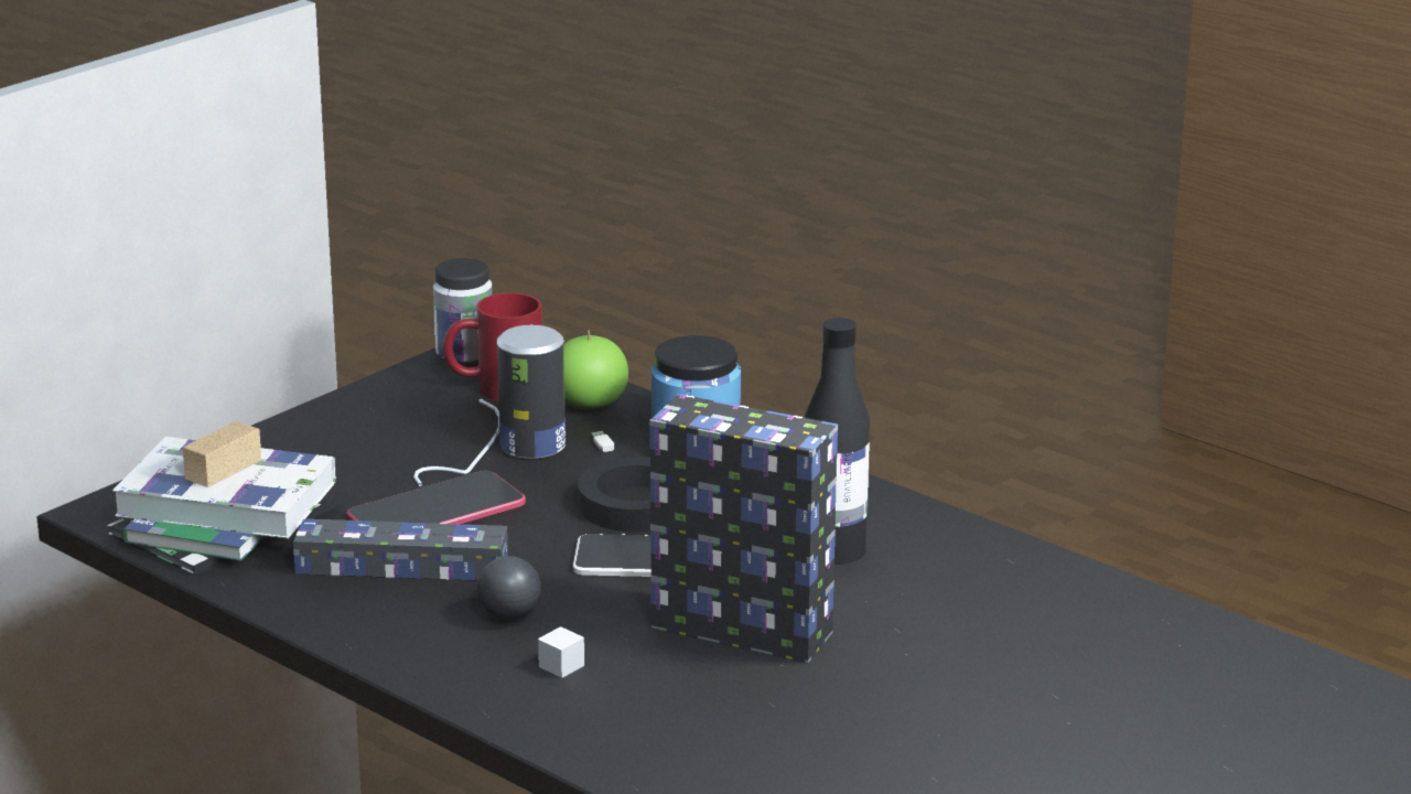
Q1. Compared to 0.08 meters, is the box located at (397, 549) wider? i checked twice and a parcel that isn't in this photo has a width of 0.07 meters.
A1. No

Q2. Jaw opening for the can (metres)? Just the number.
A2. 0.06

